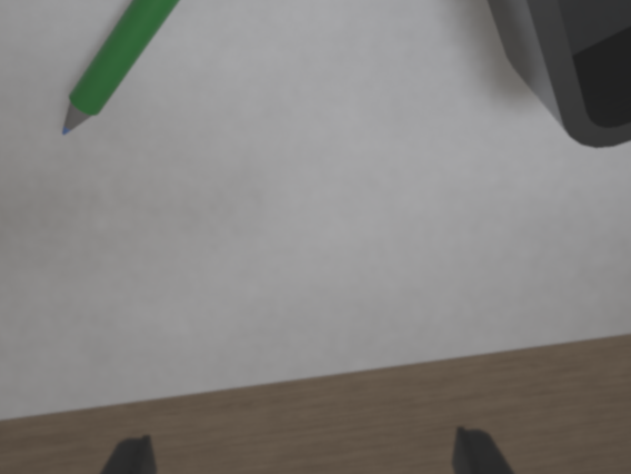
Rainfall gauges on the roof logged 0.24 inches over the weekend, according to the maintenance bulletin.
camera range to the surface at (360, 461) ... 73.9 inches
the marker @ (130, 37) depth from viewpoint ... 7.7 inches
